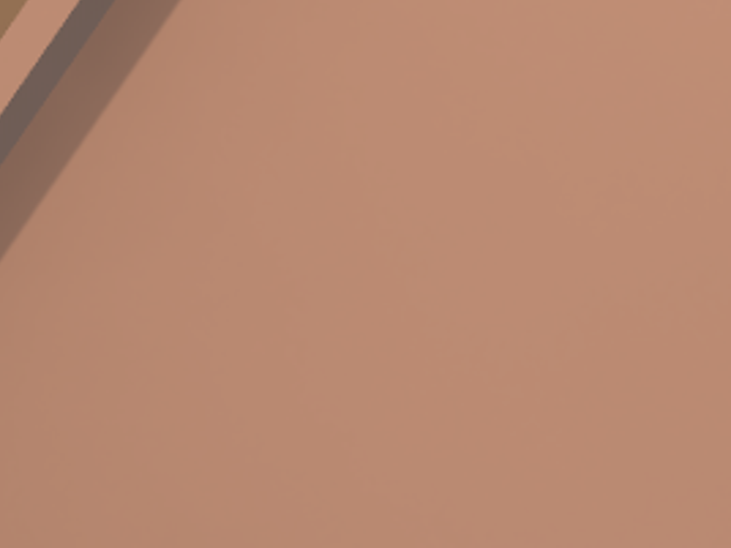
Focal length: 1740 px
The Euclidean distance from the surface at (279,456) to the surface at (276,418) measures 0.3 cm.
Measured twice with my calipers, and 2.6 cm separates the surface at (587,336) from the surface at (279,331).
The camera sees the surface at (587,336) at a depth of 14.7 cm.
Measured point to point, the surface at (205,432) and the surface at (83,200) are 2.2 cm apart.
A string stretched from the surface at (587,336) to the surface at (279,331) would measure 2.6 cm.
